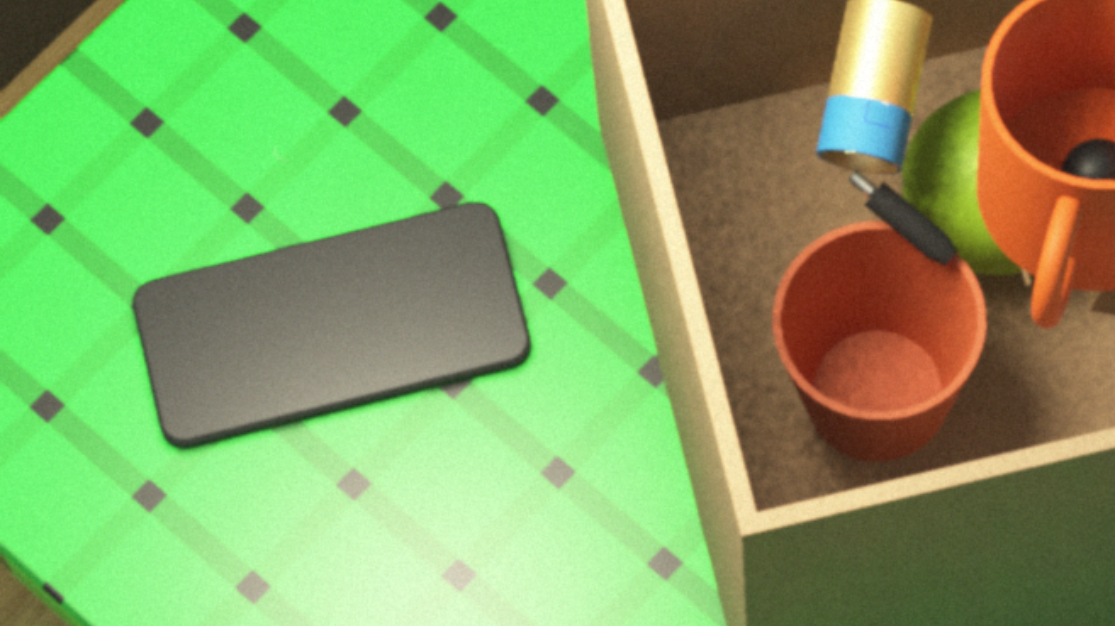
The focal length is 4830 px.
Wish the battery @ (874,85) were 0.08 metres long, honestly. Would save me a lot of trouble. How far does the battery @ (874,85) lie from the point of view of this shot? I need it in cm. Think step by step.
True size ≈ 6.5 cm
Opposite edges: (857, 169), (891, 0)
Size in the image = sqrt((891 - 857)^2 + (169 - 0)^2) = 172 px
Distance = focal length * true size / size in the image = 4830 * 6.5 / 172 = 182.5 cm
